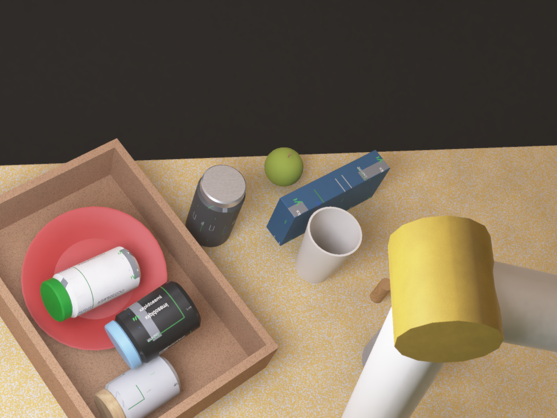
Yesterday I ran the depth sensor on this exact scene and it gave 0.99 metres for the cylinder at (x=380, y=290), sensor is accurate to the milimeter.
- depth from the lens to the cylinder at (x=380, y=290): 0.99 metres
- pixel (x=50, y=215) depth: 0.966 metres
